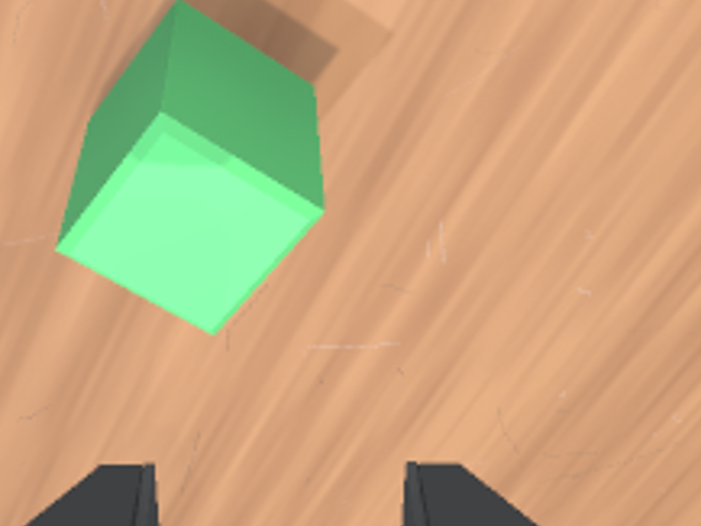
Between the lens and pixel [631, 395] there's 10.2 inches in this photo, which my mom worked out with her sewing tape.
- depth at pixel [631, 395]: 10.2 inches
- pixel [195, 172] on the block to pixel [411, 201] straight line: 2.7 inches
